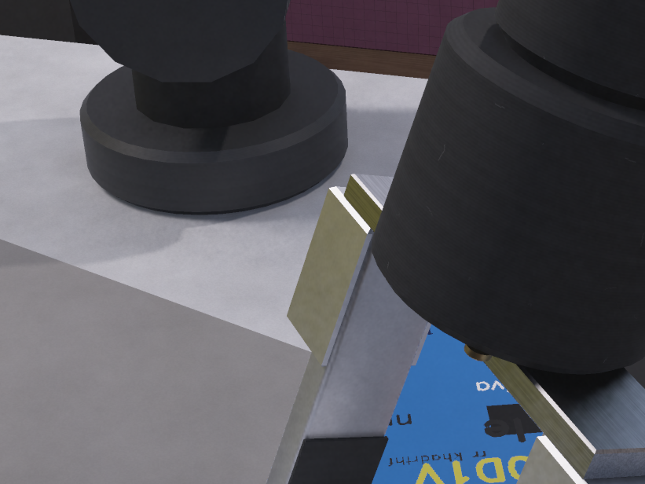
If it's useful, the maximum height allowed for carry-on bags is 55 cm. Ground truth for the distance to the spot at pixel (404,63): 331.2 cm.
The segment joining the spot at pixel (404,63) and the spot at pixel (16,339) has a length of 264.4 cm.
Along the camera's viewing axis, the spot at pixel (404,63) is 331.2 cm out.
